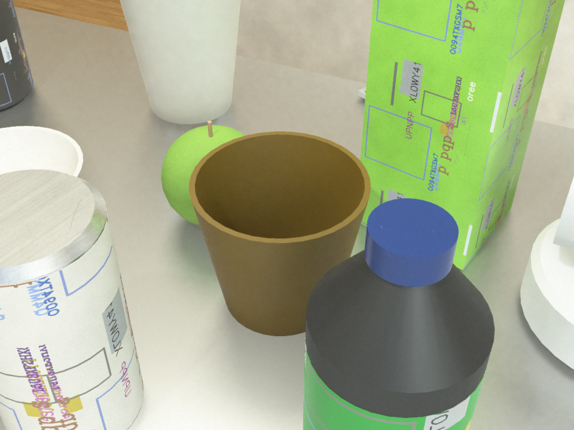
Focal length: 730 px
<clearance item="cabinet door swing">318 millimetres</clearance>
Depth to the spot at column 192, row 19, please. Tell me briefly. Roughly 481 millimetres from the viewpoint.
